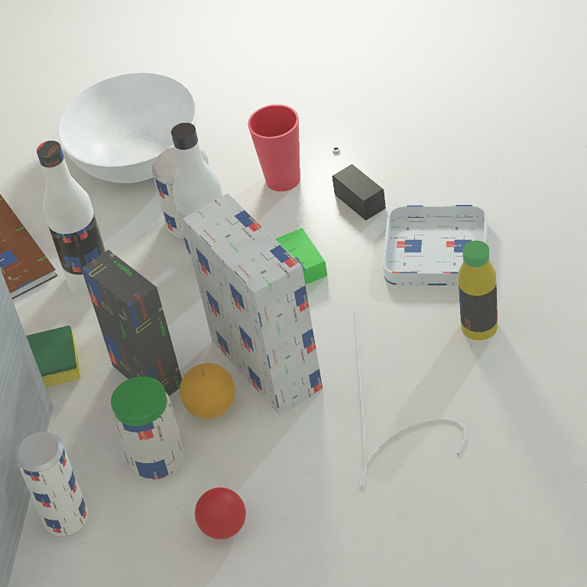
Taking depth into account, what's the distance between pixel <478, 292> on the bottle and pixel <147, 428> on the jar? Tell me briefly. Pixel <478, 292> on the bottle and pixel <147, 428> on the jar are 0.42 metres apart.
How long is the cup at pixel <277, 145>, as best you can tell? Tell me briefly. The overall length of the cup at pixel <277, 145> works out to 0.12 metres.
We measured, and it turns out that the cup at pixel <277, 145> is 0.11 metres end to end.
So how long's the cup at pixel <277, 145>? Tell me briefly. Along its longest axis, the cup at pixel <277, 145> measures 0.11 metres.
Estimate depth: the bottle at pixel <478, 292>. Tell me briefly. The bottle at pixel <478, 292> sits 1.65 metres from the camera.
